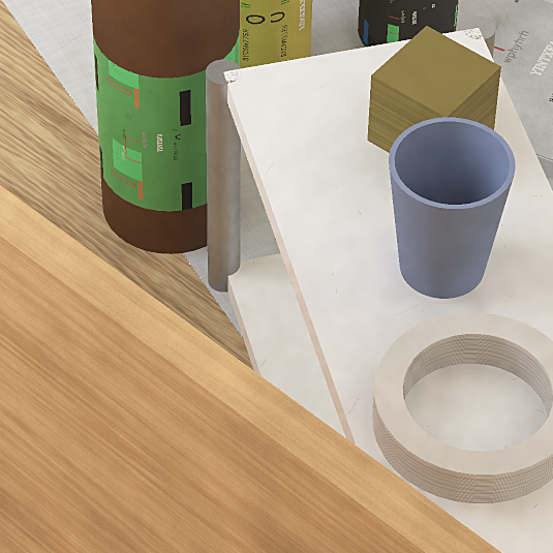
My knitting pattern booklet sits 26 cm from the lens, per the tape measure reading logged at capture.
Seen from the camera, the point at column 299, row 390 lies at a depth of 153 cm.
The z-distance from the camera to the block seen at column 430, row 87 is 139 cm.
